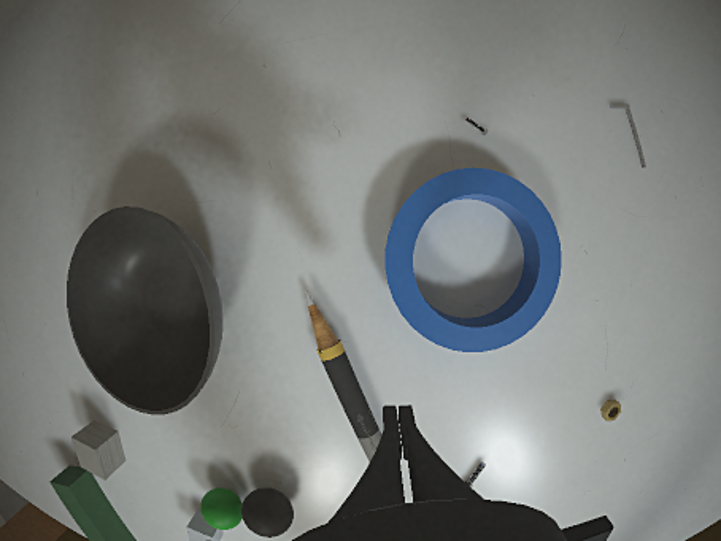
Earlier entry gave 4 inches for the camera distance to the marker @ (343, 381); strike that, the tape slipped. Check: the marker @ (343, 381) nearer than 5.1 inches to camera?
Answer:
No.
